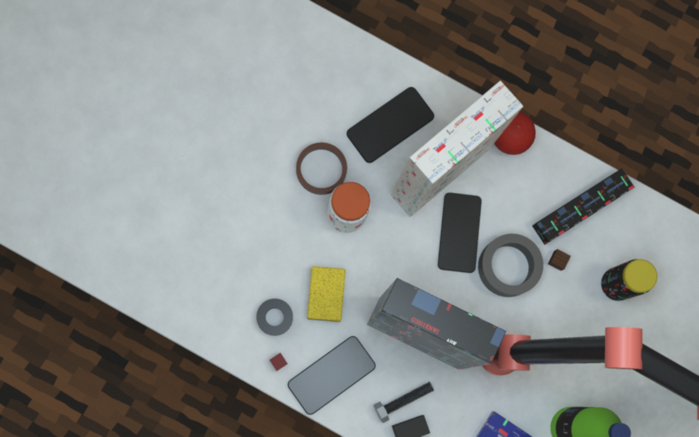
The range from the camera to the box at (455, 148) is 1.73 metres.
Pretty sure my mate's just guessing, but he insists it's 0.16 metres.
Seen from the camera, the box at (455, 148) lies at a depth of 1.73 metres.
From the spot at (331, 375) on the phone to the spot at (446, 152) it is 0.49 metres.
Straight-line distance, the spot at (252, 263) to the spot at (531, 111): 1.01 metres.
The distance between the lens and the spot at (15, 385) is 2.56 metres.
